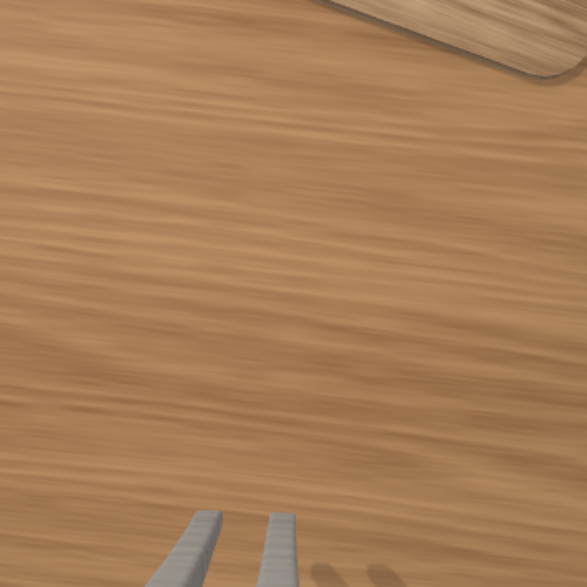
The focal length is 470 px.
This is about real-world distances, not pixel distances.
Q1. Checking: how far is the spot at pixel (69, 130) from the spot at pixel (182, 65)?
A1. Approximately 3.8 centimeters

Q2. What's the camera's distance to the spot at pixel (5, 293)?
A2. Approximately 14.3 centimeters

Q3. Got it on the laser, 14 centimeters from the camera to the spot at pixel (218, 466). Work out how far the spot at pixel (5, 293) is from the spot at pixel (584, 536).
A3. Approximately 19.1 centimeters

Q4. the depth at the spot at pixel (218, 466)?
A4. 14 centimeters

